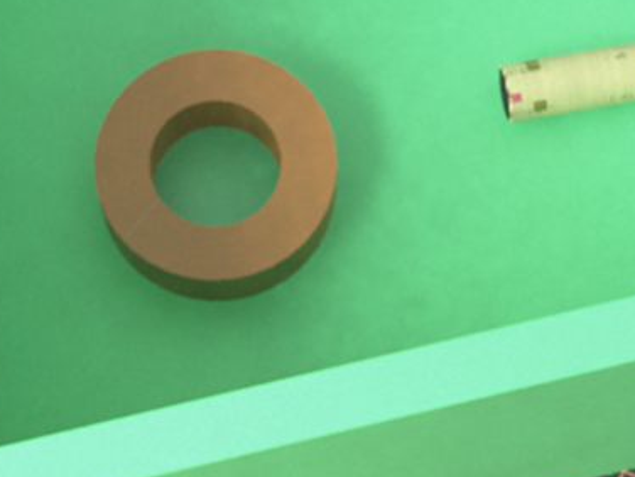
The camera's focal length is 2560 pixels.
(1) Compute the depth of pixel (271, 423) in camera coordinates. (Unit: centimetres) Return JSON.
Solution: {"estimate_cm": 50}
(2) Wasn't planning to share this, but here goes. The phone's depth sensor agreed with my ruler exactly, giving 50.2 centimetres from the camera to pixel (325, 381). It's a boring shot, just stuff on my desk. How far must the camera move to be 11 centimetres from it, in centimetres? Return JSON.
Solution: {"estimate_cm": 39.2}
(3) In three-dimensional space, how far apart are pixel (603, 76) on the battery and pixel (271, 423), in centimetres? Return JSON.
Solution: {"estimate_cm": 17.1}
